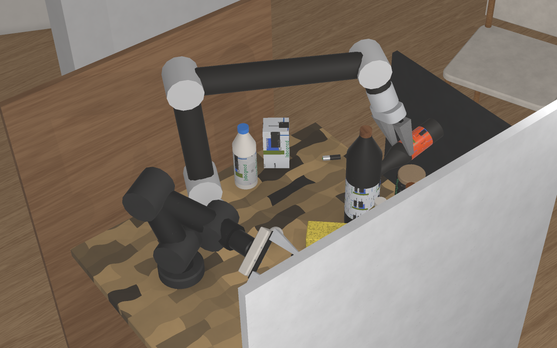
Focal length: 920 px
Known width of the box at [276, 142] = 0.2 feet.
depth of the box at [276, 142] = 7.1 feet
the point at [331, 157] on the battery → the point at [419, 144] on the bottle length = 0.8 feet
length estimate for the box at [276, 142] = 0.4 feet
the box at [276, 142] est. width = 0.2 feet
